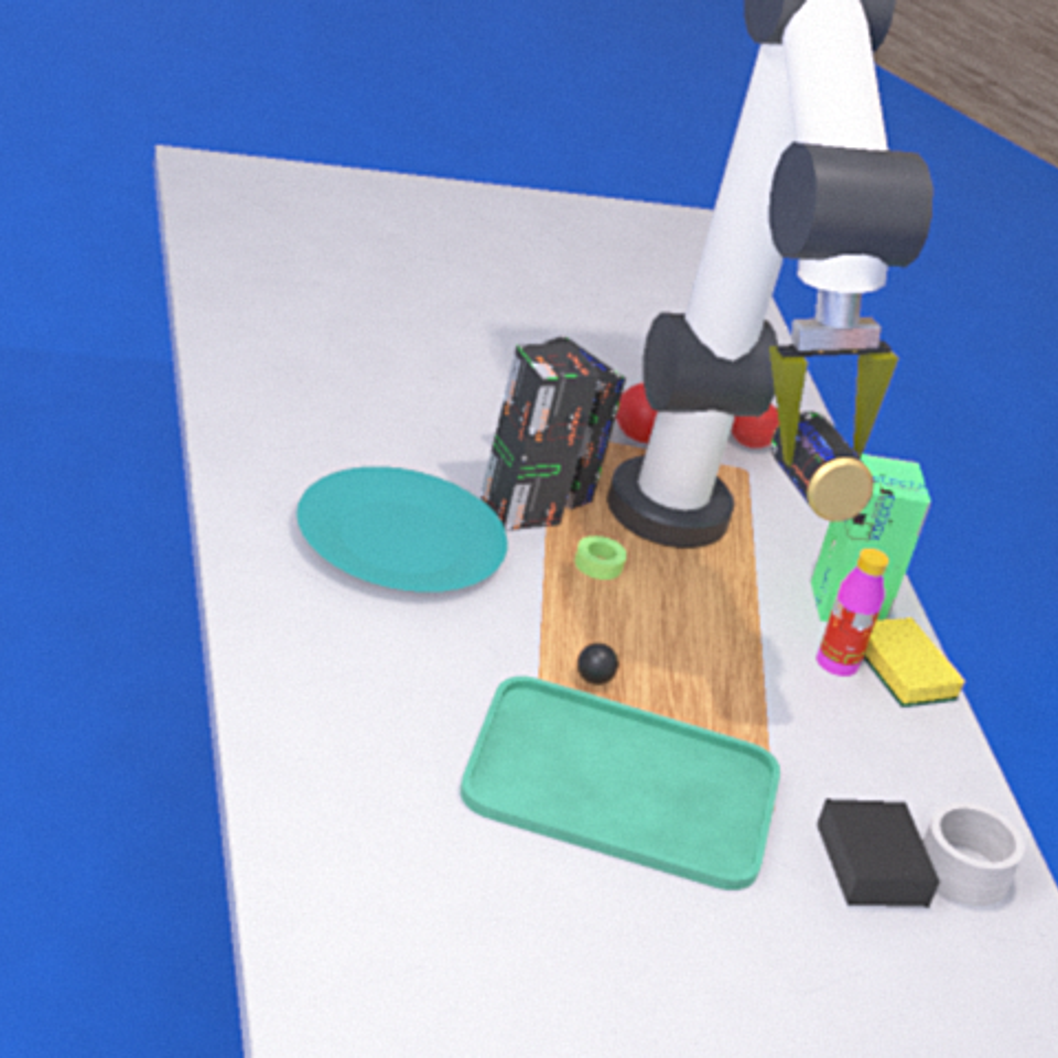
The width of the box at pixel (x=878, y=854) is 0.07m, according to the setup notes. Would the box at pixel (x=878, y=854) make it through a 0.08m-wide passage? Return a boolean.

True

